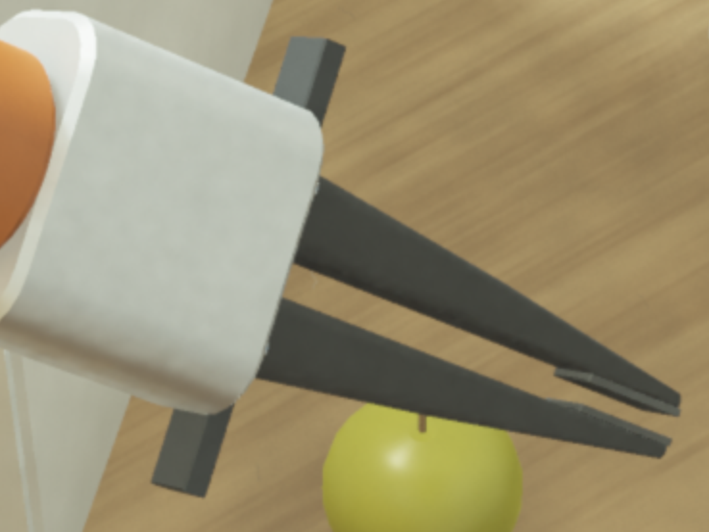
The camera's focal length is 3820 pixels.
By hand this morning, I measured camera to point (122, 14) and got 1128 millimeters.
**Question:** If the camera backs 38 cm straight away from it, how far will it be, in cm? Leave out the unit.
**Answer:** 150.8

